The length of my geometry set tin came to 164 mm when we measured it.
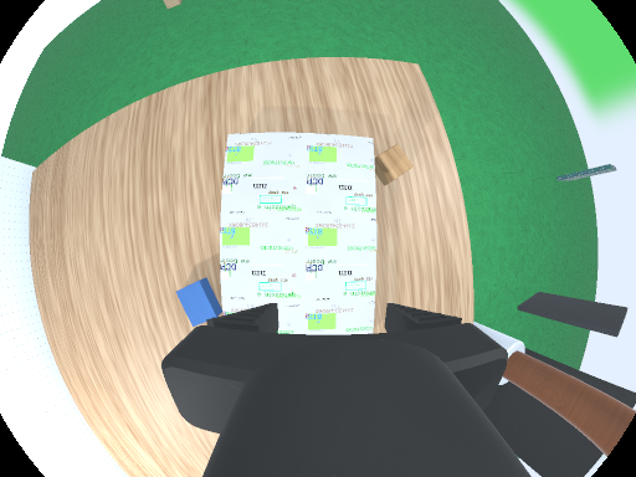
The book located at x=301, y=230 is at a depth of 208 mm.
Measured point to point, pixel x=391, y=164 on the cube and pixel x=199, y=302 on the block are 246 mm apart.
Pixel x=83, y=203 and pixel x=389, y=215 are 439 mm apart.
